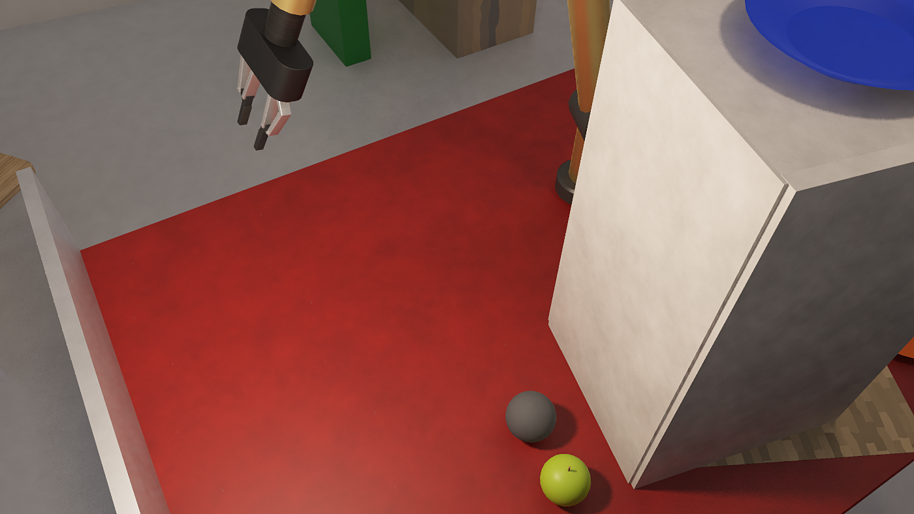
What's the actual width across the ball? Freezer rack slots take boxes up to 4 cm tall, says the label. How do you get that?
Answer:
Distance from the camera ≈ 91.1 cm
Edge pixels: (505, 416), (555, 416)
Apparent size = 555 - 505 = 50 px
Focal length ≈ 710 px
Real size = distance from the camera · apparent size / focal length = 91.1 · 50 / 710 = 6.4 cm
